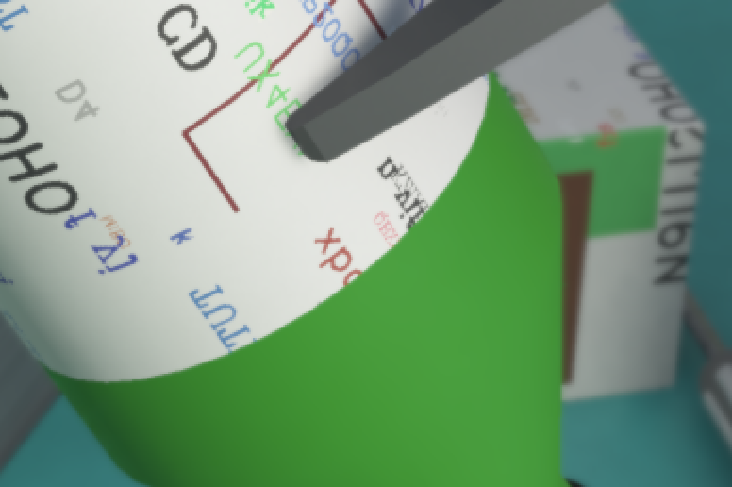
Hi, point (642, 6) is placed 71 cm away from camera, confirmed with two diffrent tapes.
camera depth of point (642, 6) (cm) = 71
